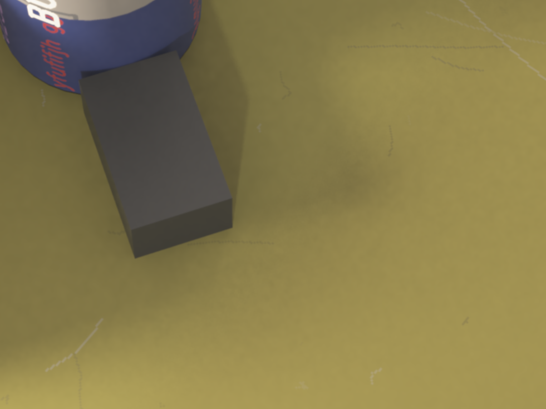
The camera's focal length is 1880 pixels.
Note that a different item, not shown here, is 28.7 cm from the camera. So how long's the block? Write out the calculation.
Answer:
Depth: about 58.0 cm
Edges: (126, 65), (188, 242)
Span in the image = sqrt((188 - 126)^2 + (242 - 65)^2) = 188 px
Physical span = depth * span in the image / focal length = 58.0 * 188 / 1880 = 5.8 cm
